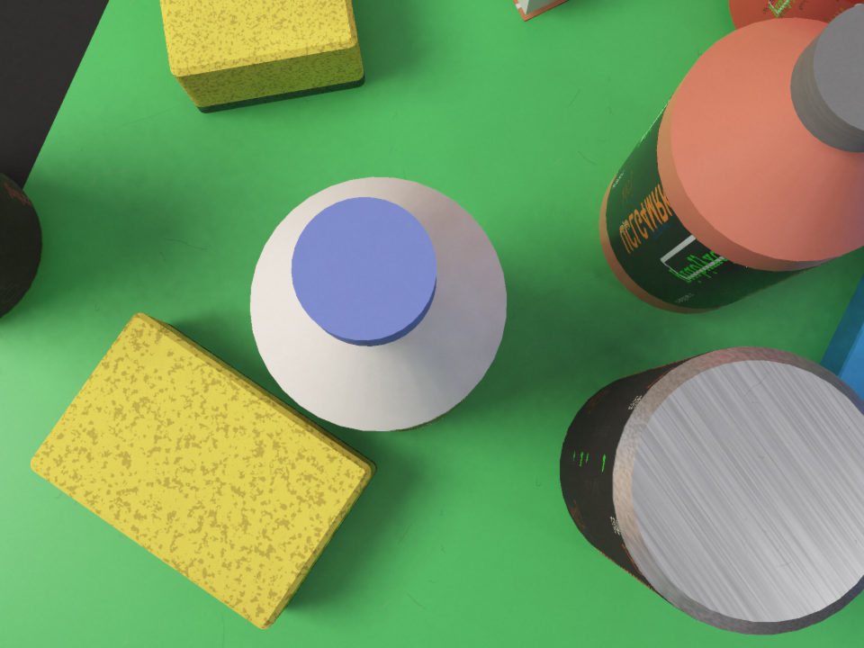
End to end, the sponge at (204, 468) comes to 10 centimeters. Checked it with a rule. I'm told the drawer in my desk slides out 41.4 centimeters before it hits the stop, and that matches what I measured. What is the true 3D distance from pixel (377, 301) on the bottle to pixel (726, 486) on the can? It comes to 10.8 centimeters.
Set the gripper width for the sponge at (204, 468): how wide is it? 6.6 centimeters wide.
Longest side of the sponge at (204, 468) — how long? That's given as 10 centimeters.
